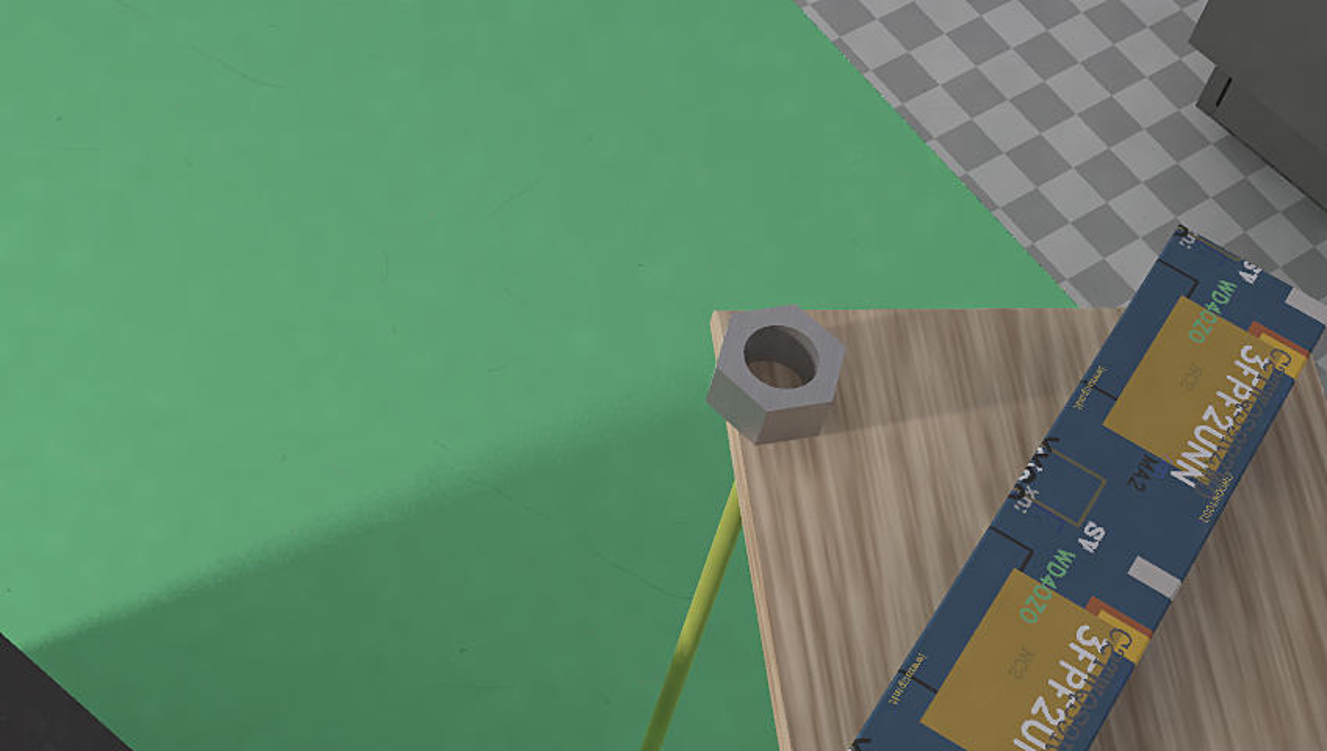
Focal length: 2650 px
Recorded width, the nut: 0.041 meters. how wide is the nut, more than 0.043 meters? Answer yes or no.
No

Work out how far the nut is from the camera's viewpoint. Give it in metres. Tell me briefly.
0.923 meters.

